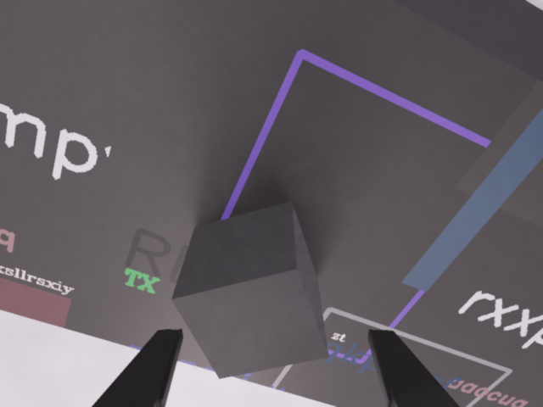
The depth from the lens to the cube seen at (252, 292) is 14.7 cm.
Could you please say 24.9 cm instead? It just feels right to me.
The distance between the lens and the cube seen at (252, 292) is 14.7 cm.
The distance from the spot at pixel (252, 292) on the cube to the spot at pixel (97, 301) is 11.7 cm.
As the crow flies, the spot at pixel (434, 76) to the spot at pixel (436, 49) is 1 cm.
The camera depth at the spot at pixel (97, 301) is 21.8 cm.
